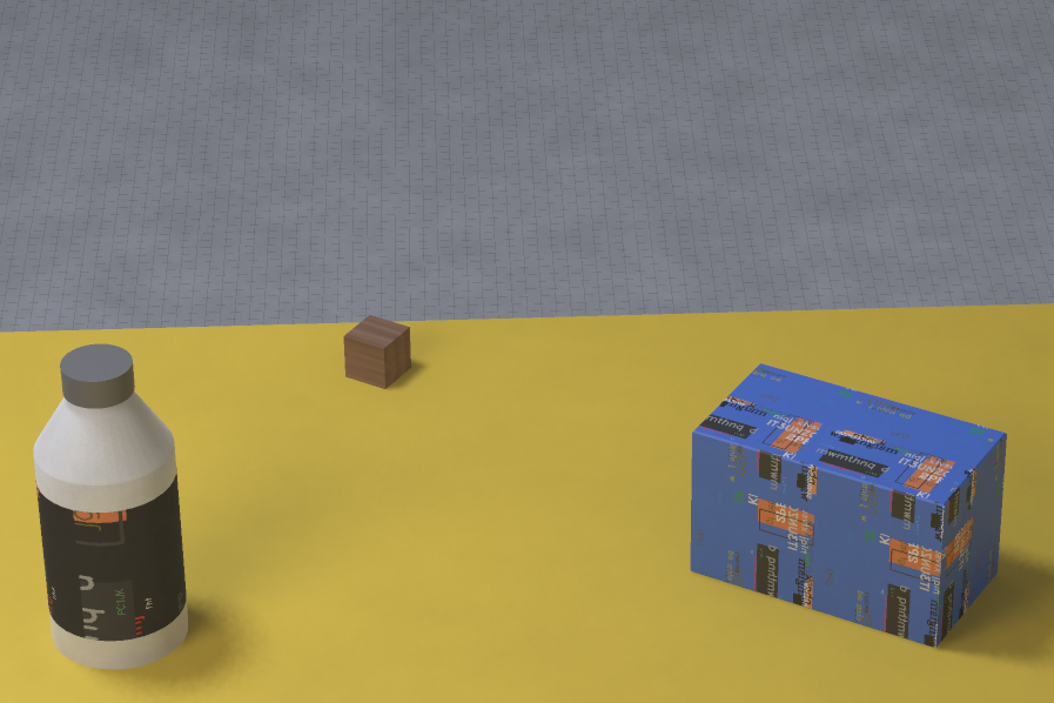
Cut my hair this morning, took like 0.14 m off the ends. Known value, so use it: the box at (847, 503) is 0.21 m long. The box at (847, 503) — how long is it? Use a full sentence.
The overall length of the box at (847, 503) works out to 0.21 m.
